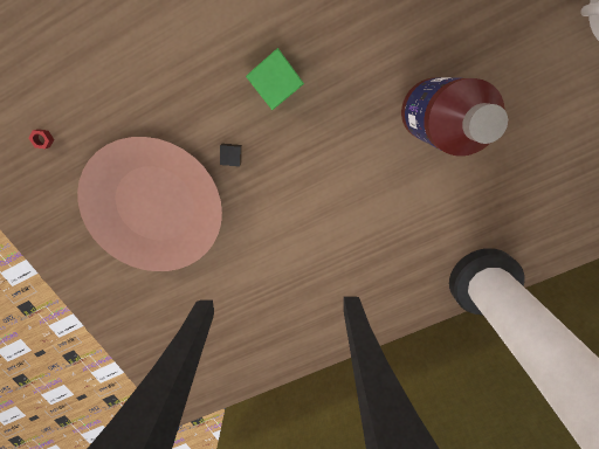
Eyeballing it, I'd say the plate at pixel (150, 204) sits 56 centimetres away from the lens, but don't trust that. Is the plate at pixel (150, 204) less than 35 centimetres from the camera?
Nope

